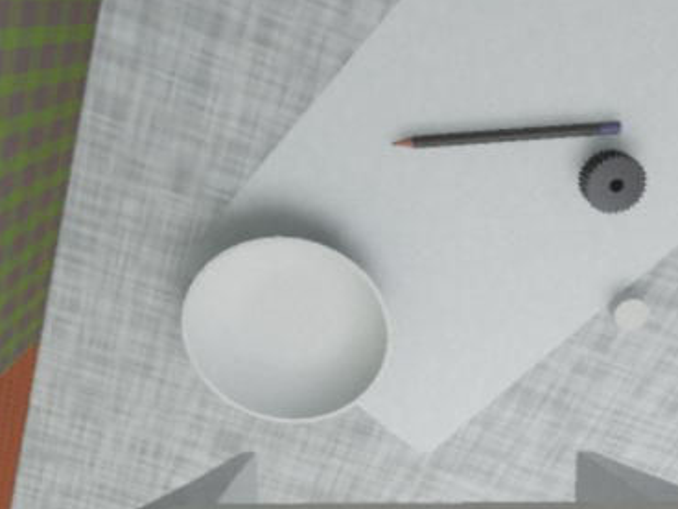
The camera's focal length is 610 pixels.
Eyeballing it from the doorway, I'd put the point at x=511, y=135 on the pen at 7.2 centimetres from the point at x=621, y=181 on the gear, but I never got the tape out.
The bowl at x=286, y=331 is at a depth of 40.8 centimetres.
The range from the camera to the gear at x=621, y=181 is 33.8 centimetres.
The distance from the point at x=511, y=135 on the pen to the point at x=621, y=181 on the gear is 6.9 centimetres.
